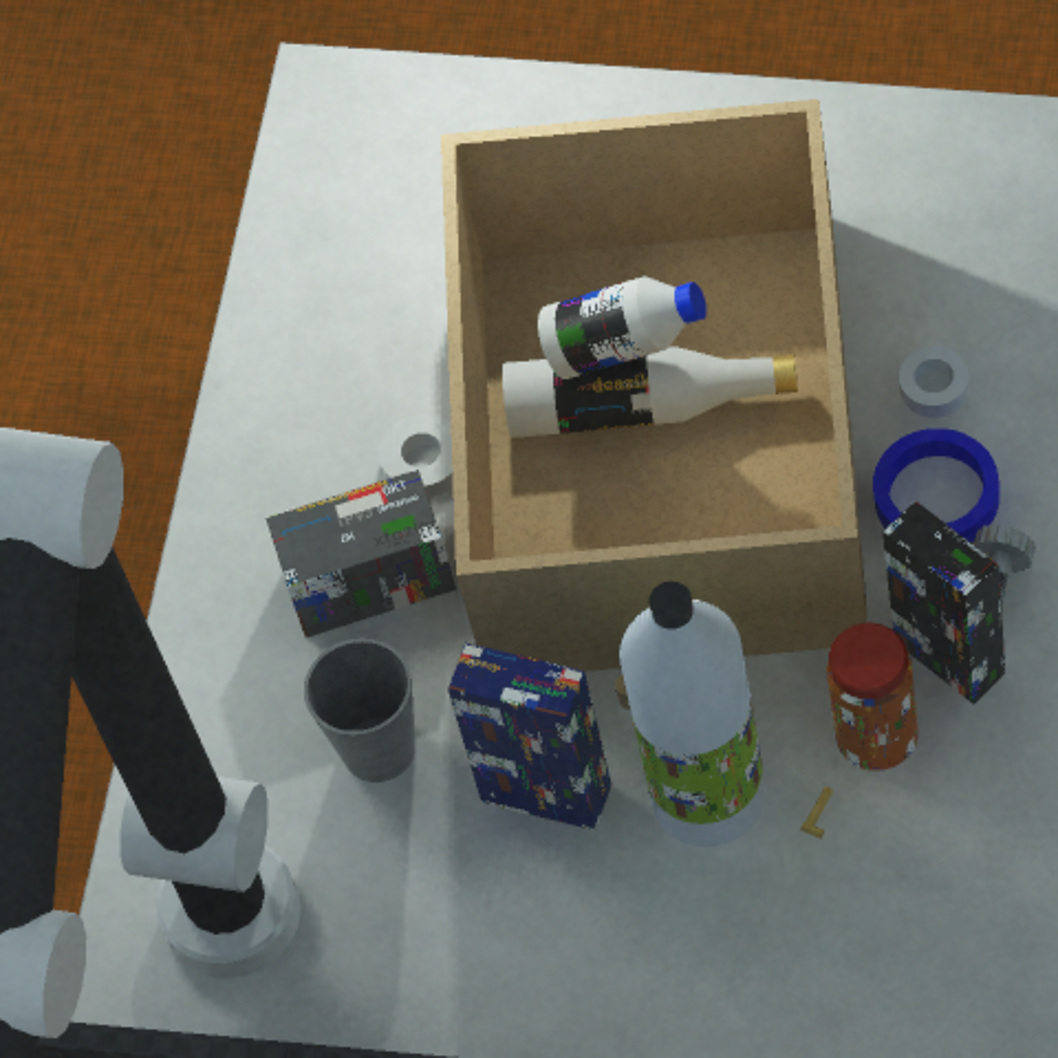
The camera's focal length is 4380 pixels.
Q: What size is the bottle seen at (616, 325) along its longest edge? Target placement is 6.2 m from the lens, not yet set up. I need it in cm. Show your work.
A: Distance from the camera ≈ 341.2 cm
Opposite edges: (544, 346), (704, 298)
Apparent size = √((704 − 544)² + (346 − 298)²) = 167 px
Physical size = distance from the camera × apparent size / focal length = 341.2 × 167 / 4380 = 13.0 cm
